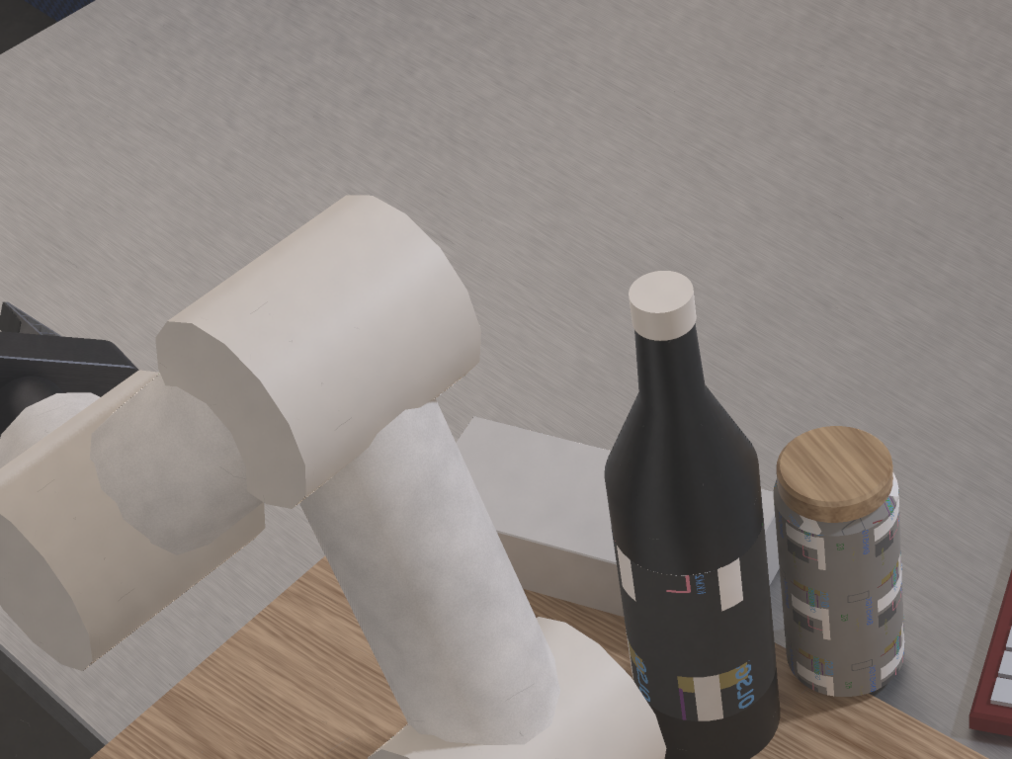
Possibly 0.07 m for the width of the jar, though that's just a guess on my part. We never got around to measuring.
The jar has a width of 0.06 m.
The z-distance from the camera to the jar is 1.35 m.
